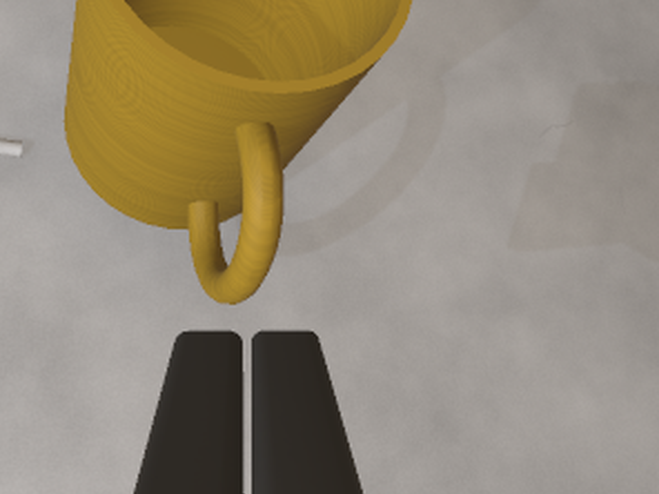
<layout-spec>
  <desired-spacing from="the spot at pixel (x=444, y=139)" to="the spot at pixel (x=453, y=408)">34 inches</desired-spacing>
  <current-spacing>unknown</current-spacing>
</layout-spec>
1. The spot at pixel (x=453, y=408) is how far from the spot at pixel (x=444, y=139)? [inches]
Somewhere around 4.1 inches.
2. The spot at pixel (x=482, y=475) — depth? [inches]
Looks like 11.3 inches.
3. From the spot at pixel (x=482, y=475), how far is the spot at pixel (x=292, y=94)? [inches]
I get 6.7 inches.
